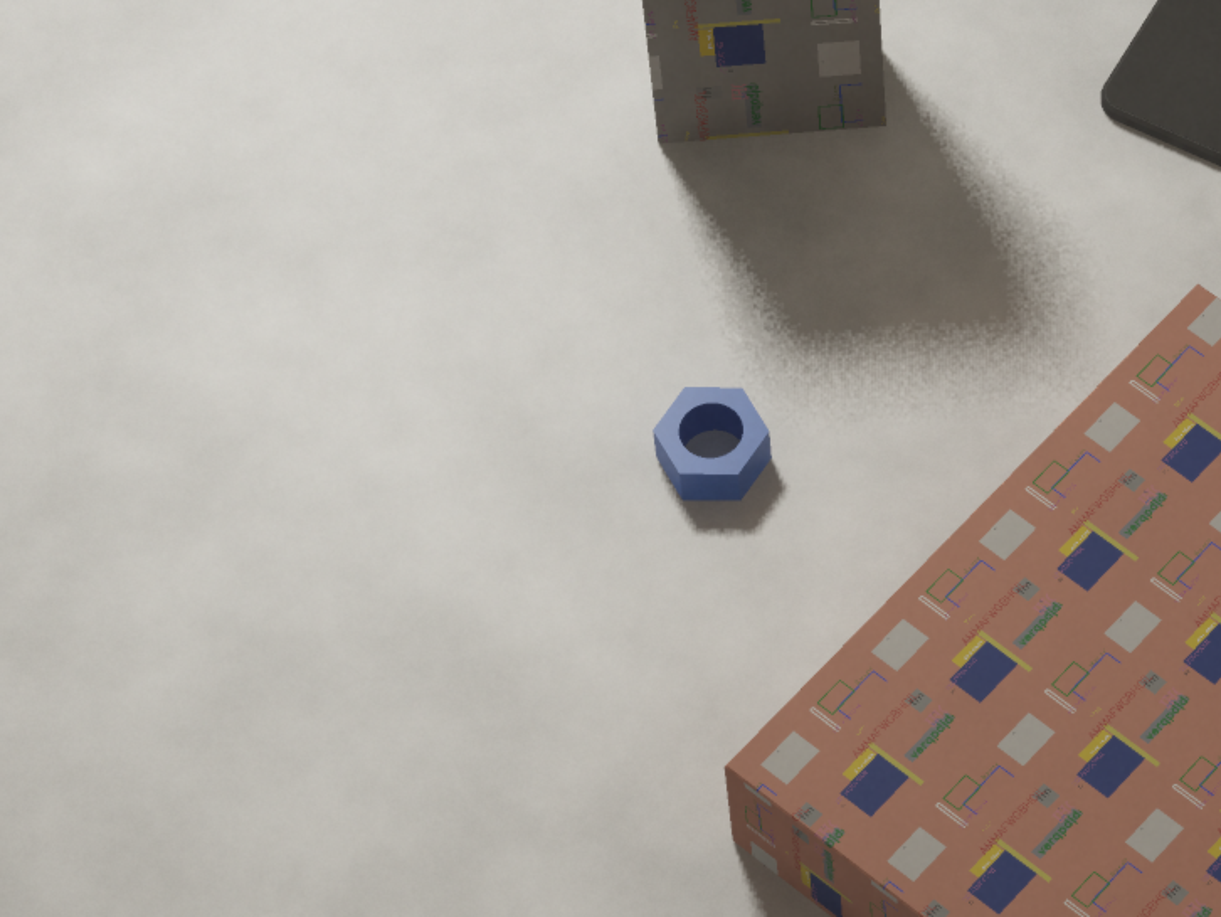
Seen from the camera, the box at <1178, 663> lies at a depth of 7 feet.
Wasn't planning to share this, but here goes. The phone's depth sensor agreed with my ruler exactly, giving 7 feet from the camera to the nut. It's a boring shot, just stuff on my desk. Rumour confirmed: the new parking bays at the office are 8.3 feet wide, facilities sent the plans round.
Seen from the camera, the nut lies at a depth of 7 feet.
